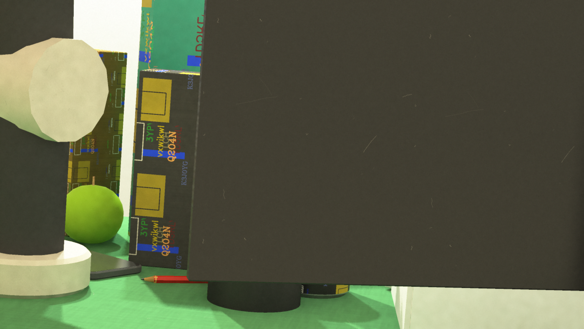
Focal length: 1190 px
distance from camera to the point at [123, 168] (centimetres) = 189.5
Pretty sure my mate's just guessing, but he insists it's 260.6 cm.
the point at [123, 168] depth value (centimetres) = 189.5
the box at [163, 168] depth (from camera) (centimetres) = 122.6
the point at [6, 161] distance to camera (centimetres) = 107.3
